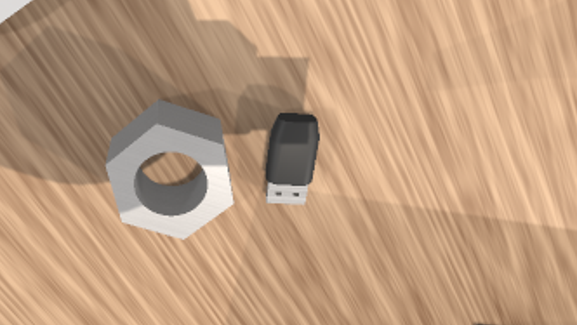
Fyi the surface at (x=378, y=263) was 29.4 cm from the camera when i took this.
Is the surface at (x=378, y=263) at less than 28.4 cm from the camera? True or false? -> false
